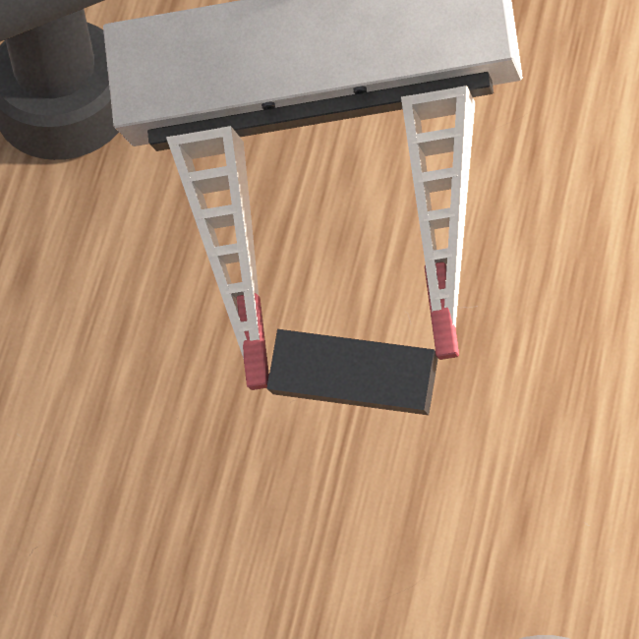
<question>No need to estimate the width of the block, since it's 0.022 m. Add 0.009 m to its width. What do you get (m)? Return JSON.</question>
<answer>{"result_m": 0.031}</answer>
